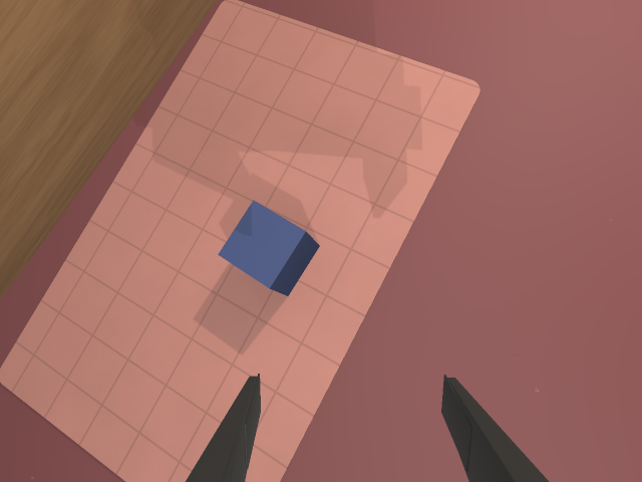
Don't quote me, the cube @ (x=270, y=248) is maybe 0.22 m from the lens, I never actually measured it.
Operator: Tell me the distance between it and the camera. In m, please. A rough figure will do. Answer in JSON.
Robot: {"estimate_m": 0.28}
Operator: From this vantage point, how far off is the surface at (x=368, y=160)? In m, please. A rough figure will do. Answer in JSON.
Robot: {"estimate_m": 0.32}
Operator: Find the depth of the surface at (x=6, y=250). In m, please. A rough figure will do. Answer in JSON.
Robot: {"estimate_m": 0.73}
